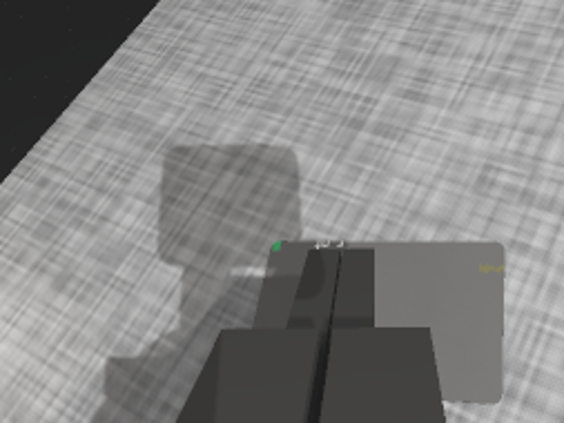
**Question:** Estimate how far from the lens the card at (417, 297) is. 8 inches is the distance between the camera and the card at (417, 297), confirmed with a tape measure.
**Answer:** 8 inches

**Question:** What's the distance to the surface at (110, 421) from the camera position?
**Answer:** approx. 9 inches

